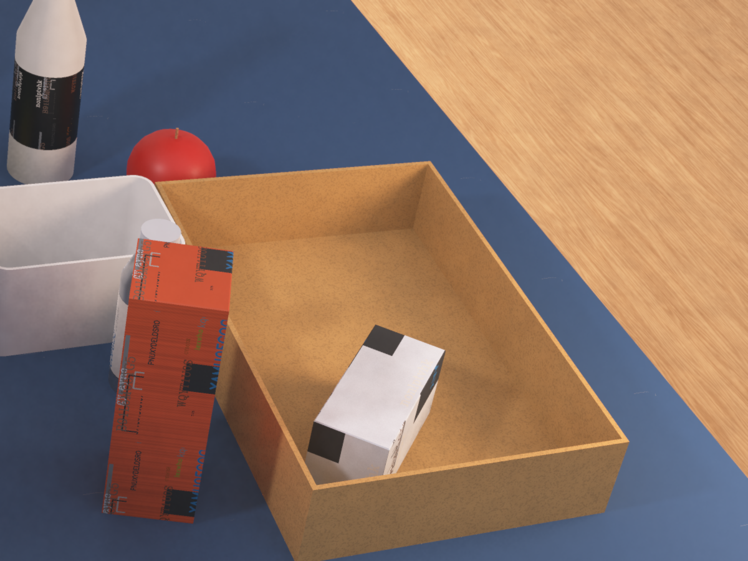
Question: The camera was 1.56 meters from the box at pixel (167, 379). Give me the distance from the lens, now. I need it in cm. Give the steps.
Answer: Distance from the camera ≈ 156.0 cm (your figure)
So the depth is 156.0 cm.
